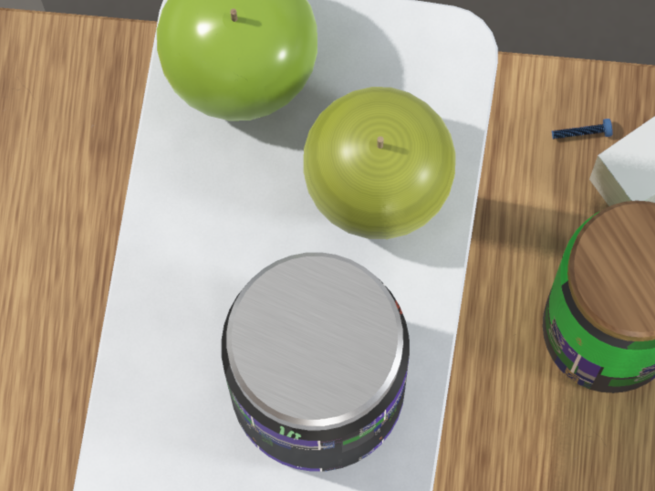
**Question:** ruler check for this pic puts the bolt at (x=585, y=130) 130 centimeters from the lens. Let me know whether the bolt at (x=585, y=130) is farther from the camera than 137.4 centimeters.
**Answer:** No.

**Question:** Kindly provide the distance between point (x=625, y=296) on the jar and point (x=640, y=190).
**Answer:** 11.1 centimeters.

